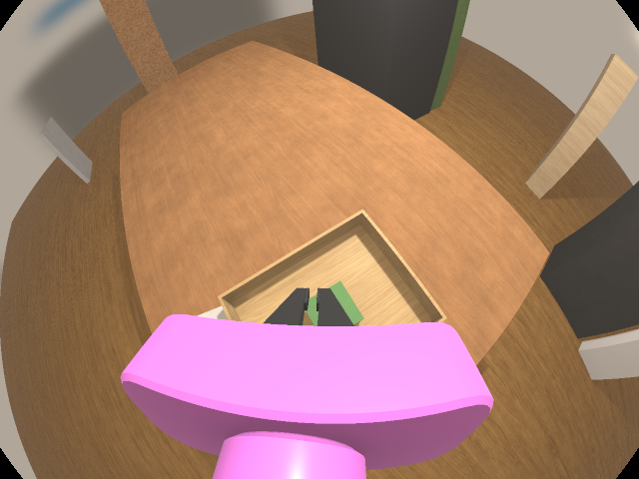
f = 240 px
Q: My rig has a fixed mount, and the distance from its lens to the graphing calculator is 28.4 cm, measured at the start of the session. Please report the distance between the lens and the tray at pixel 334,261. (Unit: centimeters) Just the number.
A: 40.2
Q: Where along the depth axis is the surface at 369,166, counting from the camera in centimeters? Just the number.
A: 48.8
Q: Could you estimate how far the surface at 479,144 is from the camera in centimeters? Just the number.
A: 133.7
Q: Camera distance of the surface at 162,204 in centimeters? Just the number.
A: 49.4
